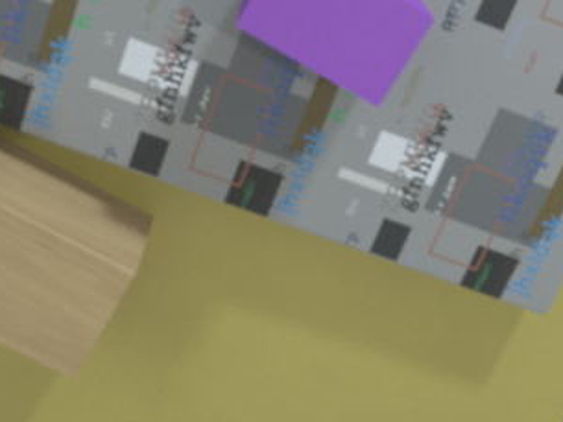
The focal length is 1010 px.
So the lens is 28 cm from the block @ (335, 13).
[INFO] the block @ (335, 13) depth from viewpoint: 28 cm.
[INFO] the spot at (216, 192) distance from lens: 33.7 cm.
